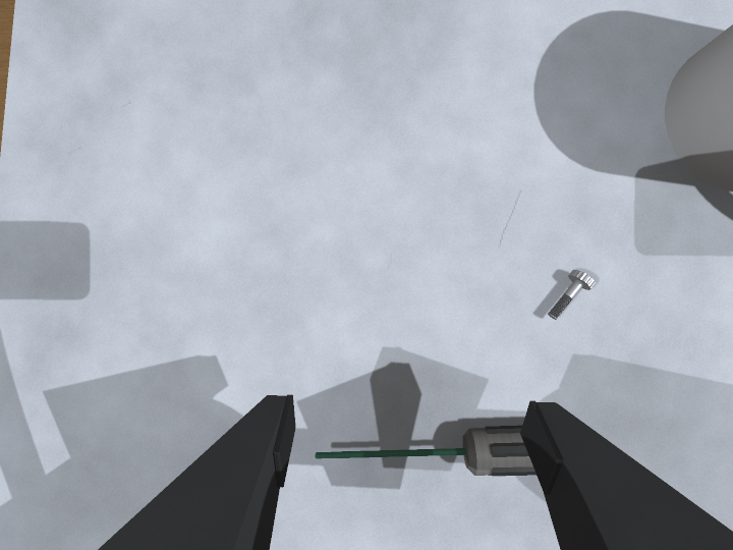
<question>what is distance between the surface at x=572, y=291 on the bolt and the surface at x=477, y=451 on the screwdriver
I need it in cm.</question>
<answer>8.8 cm.</answer>
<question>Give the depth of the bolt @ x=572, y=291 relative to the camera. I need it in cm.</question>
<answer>19.5 cm.</answer>
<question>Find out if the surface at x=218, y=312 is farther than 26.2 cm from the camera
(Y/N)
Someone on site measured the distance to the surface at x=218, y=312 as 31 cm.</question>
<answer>Y.</answer>
